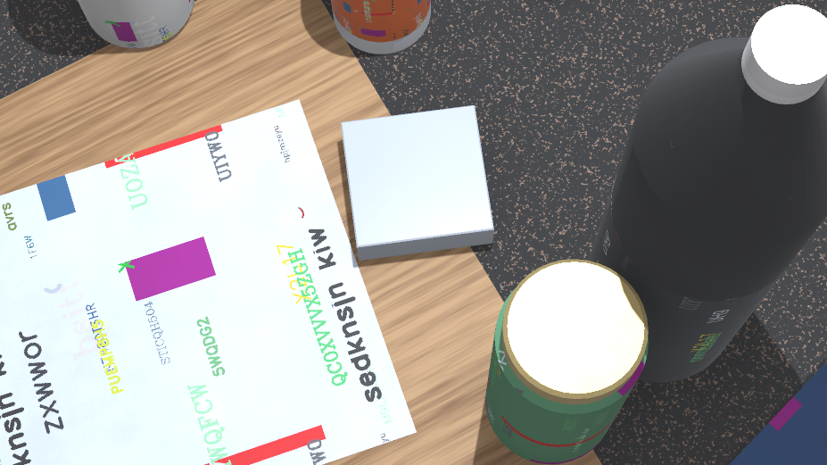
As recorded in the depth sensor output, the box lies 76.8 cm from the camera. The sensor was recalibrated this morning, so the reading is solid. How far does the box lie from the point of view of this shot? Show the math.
Distance from the camera ≈ 76.8 cm (your figure)
Answer: 76.8 cm
